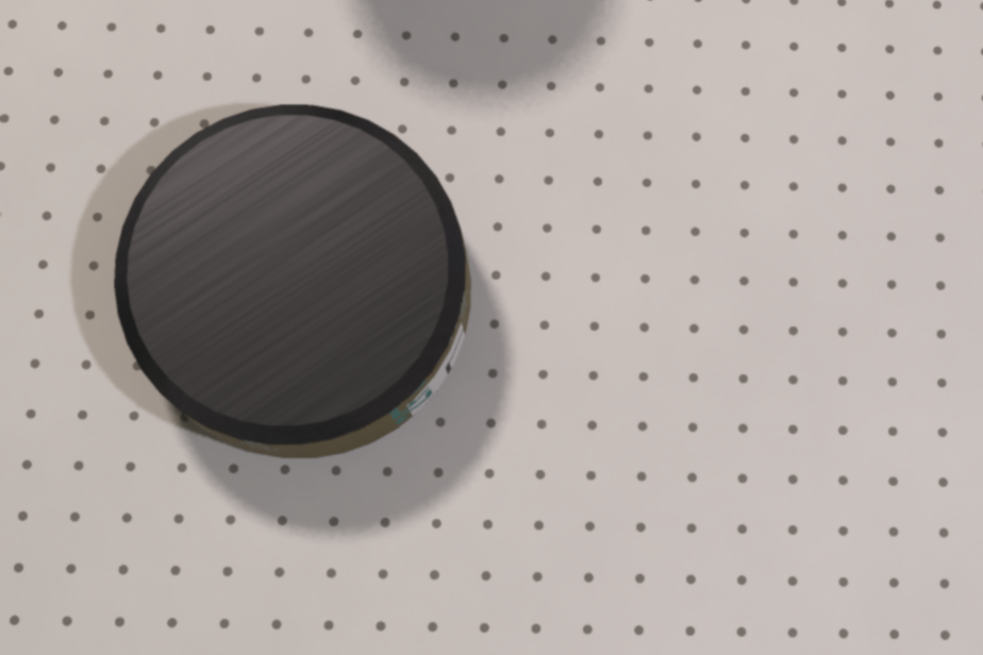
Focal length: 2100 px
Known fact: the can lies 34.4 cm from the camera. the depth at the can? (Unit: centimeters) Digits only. 34.4
